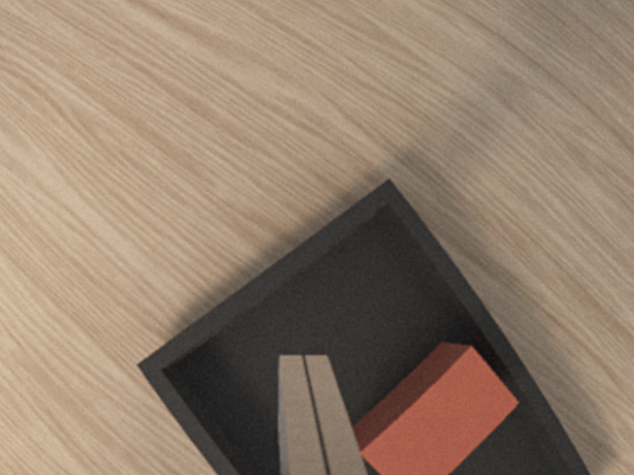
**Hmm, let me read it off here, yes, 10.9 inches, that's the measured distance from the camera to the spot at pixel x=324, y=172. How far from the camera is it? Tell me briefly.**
The depth is 10.9 inches.

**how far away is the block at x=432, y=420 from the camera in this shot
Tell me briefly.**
8.2 inches.

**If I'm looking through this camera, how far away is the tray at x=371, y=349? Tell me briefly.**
10.1 inches from the camera.

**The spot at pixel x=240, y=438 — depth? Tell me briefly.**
The depth is 9.6 inches.

